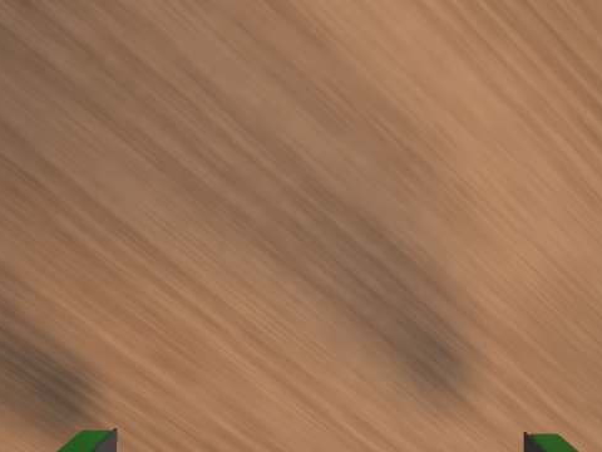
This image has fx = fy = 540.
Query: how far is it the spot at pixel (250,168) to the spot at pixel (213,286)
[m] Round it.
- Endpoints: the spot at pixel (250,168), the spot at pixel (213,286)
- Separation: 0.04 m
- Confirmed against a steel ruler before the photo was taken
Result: 0.04 m
